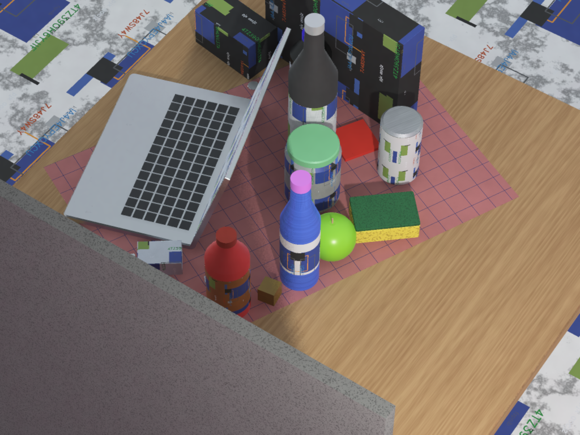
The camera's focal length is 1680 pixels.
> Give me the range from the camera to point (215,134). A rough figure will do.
Approximately 2.7 m.
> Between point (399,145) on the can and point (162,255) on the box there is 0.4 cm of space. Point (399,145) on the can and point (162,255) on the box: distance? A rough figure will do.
I think there's been a mix-up: it looks like 0.4 m, not 0.4 cm.
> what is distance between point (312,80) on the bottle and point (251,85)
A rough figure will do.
Approximately 0.3 m.
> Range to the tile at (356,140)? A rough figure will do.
Approximately 2.7 m.
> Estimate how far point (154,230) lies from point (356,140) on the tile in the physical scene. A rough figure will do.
Approximately 0.4 m.
